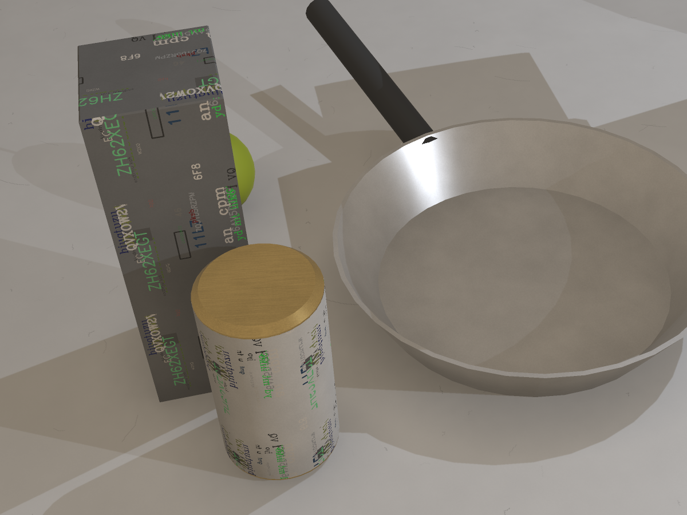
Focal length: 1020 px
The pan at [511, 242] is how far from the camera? Seen from the camera, the pan at [511, 242] lies at a depth of 0.683 m.
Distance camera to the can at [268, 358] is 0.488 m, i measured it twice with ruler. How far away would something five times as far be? Going by the figure you gave, it's 2.44 m.
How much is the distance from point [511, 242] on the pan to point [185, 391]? Measured point to point, point [511, 242] on the pan and point [185, 391] are 0.239 m apart.
